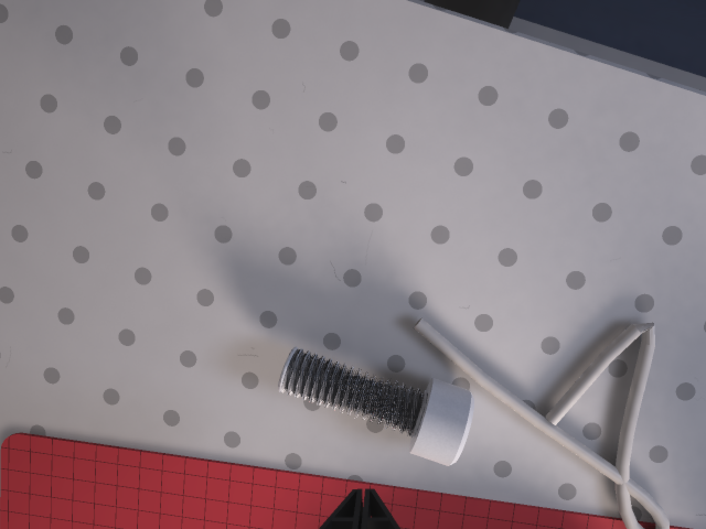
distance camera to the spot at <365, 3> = 0.22 meters
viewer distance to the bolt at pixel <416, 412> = 0.21 meters
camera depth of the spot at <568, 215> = 0.21 meters
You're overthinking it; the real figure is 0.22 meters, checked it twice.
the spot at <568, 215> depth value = 0.22 meters
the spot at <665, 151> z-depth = 0.21 meters
